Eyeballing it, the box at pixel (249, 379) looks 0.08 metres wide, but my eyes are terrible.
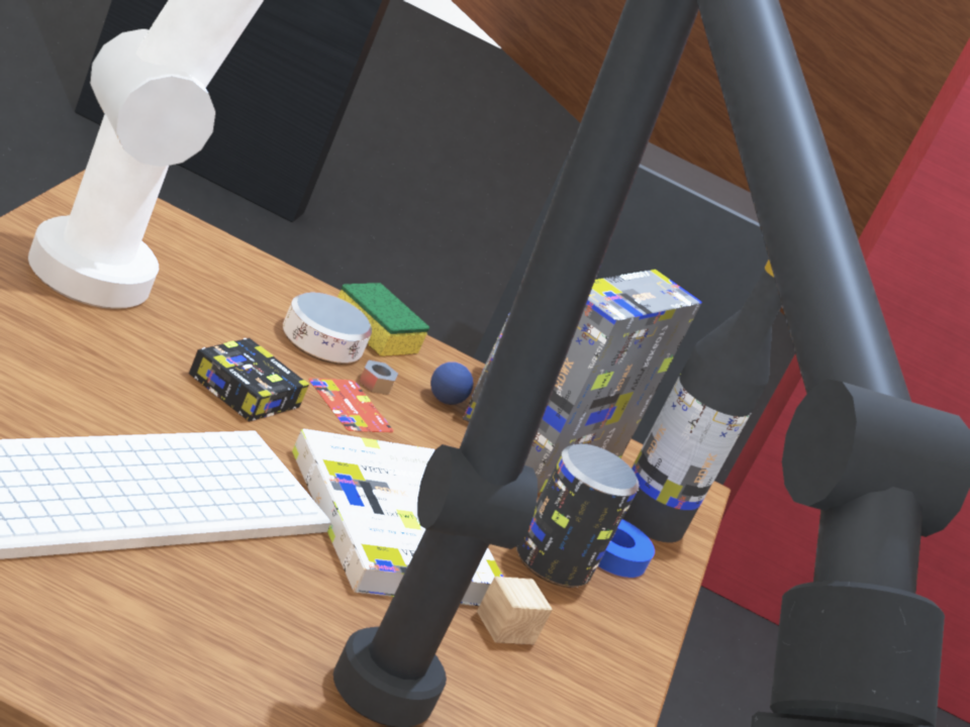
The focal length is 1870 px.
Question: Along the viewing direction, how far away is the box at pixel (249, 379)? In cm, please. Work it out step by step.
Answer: Actual span ≈ 9.4 cm
Edge pixels: (207, 347), (289, 410)
Apparent span = √((289 - 207)² + (410 - 347)²) = 103 px
Depth = focal length · actual span / apparent span = 1870 · 9.4 / 103 = 170.7 cm
